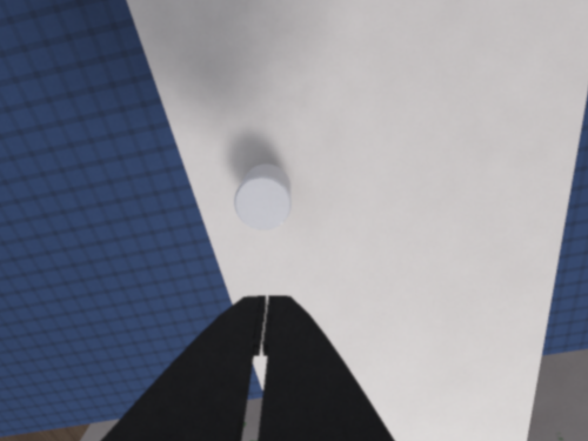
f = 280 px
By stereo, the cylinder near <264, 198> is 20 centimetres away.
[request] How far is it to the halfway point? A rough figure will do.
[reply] That comes to 10 centimetres.
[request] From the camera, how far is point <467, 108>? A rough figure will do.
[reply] Along the camera's viewing axis, point <467, 108> is 22 centimetres out.
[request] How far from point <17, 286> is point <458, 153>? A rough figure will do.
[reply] Between point <458, 153> and point <17, 286>, the distance is 43 centimetres.
